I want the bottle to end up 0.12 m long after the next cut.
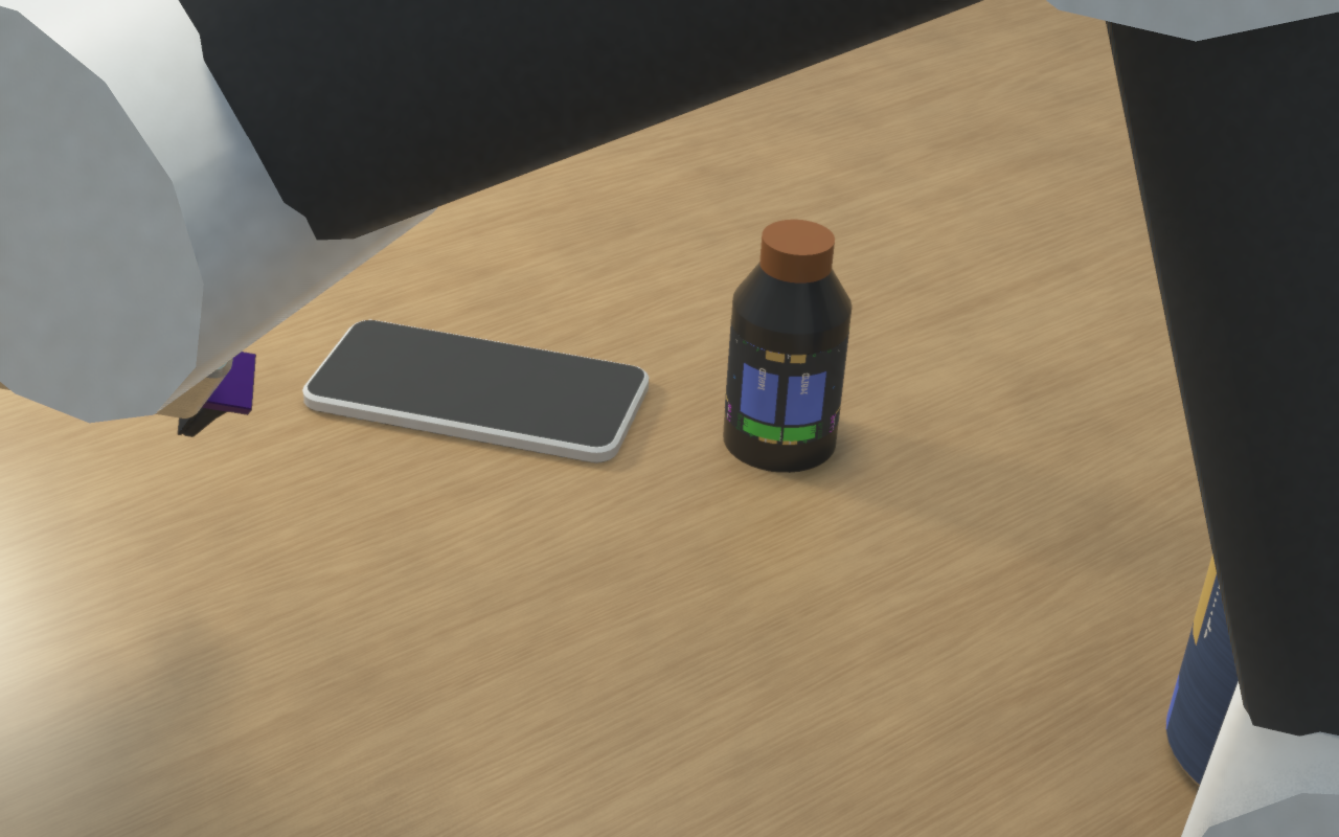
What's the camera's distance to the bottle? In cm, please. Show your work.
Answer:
Real size ≈ 10.9 cm
Edge pixels: (775, 471), (800, 220)
Size in pixels = √((800 − 775)² + (471 − 220)²) = 252 px
Focal length ≈ 1750 px
Distance = focal length × real size / size in pixels = 1750 × 10.9 / 252 = 75.7 cm
